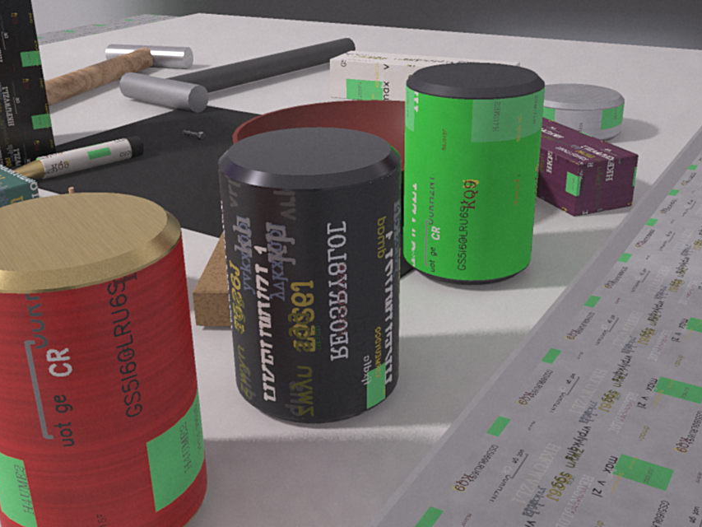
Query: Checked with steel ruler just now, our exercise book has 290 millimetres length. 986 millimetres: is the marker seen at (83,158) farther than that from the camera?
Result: no
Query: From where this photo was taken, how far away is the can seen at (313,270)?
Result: Somewhere near 320 millimetres.
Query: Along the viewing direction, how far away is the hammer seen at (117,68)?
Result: Around 969 millimetres.
